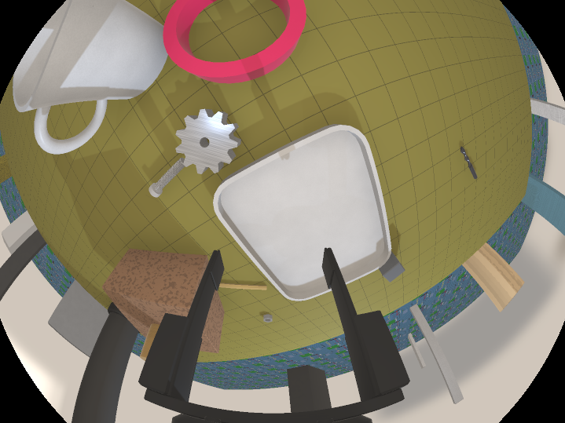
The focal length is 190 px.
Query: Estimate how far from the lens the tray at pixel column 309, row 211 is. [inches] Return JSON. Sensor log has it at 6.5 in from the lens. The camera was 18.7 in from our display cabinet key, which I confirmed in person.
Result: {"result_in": 6.5}
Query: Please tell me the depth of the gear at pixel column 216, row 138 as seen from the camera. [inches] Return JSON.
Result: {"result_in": 4.6}
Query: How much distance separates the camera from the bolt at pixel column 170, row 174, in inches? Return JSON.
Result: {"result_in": 5.2}
